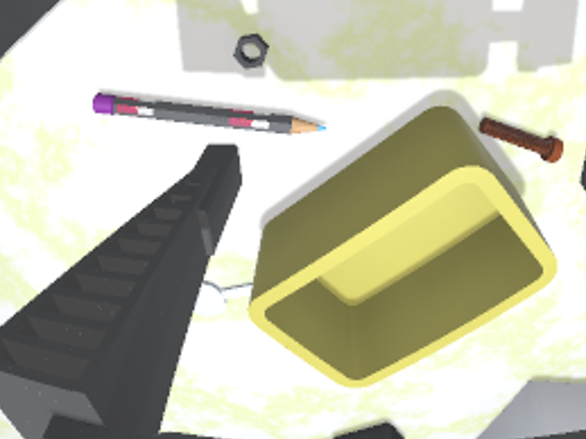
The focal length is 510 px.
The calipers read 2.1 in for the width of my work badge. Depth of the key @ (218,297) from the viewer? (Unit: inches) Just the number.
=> 11.4
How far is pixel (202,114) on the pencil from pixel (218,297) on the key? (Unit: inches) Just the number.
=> 4.5
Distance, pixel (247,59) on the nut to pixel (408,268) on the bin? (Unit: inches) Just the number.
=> 5.4
